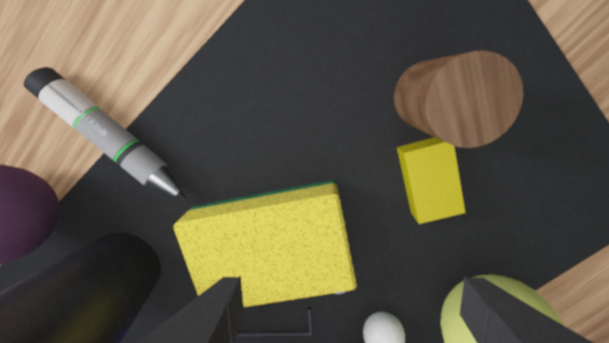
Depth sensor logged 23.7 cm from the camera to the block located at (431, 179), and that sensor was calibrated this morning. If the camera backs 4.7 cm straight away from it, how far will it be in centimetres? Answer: 28.4 cm
